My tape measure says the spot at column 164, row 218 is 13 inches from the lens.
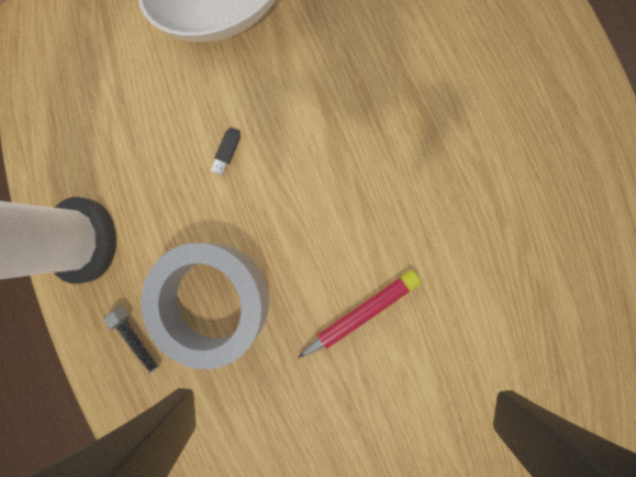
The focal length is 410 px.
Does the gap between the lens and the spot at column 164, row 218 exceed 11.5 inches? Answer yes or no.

yes

